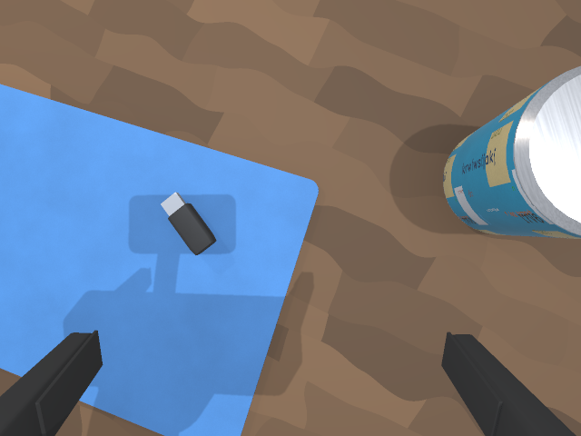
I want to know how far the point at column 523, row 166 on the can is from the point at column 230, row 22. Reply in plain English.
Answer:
That's roughly 231 mm.
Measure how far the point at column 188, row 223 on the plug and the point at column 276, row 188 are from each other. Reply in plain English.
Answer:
approx 69 mm
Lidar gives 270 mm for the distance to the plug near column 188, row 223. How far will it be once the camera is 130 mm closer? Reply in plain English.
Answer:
Going by the figure you gave, it's 140 mm.
